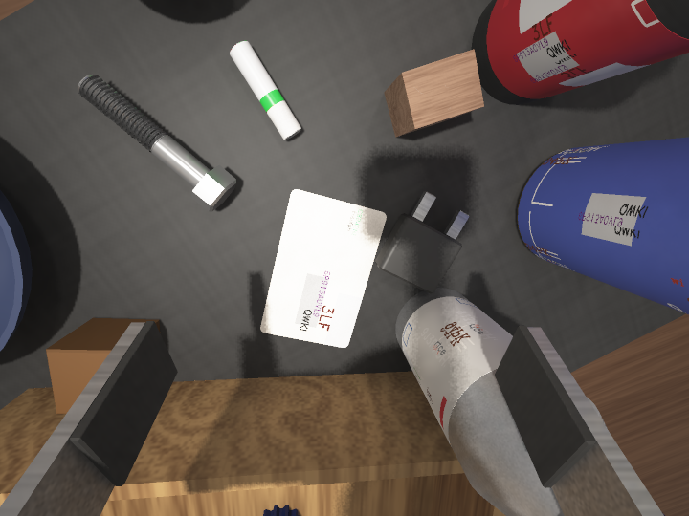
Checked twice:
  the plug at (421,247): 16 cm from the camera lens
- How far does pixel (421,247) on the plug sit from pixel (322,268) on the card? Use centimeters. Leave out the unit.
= 5.2
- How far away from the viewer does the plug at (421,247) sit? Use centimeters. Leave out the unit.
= 16
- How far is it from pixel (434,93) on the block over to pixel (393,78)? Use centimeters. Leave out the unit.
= 3.5
